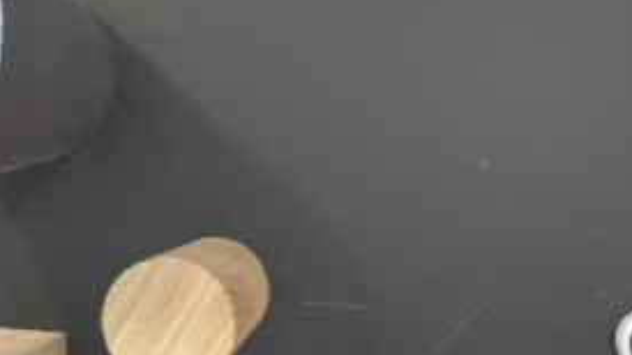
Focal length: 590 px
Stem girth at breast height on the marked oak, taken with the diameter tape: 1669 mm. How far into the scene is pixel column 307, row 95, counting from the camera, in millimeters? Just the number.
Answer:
210
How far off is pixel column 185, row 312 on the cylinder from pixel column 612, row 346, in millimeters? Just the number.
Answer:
149
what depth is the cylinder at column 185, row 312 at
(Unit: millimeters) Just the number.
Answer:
164
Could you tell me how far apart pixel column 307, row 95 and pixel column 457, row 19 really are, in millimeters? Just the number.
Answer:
57
